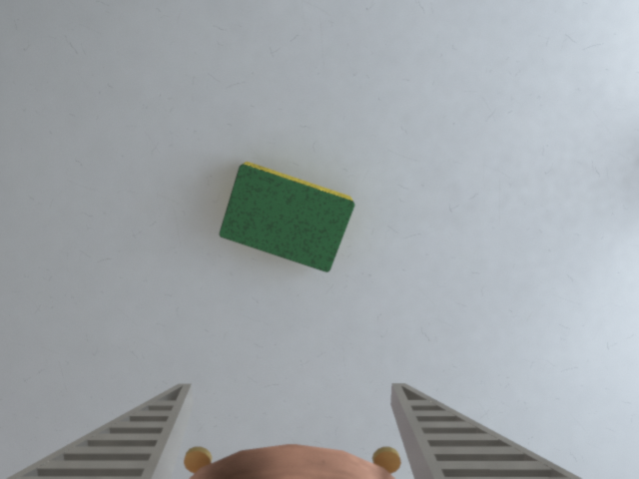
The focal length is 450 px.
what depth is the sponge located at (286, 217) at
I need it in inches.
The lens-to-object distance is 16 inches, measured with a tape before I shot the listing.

16 inches.

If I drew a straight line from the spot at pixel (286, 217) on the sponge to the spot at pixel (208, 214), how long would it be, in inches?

3.4 inches.

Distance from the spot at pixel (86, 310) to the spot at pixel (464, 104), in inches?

17 inches.

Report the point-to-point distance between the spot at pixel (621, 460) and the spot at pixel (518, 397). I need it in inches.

5.5 inches.

